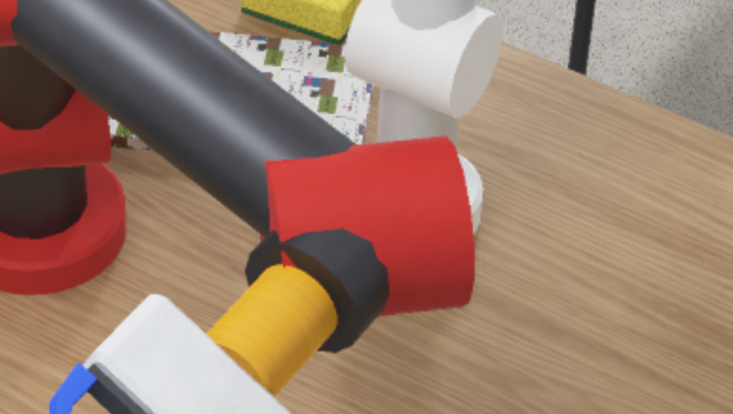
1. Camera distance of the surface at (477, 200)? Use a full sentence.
The distance between the lens and the surface at (477, 200) is 1.74 meters.
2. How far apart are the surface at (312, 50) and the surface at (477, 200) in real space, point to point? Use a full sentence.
The surface at (312, 50) and the surface at (477, 200) are 0.24 meters apart.
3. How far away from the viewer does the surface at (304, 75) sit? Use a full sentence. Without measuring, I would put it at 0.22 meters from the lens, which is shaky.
The distance from the camera to the surface at (304, 75) is 1.88 meters.
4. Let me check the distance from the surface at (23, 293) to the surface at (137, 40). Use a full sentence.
Measured point to point, the surface at (23, 293) and the surface at (137, 40) are 0.37 meters apart.
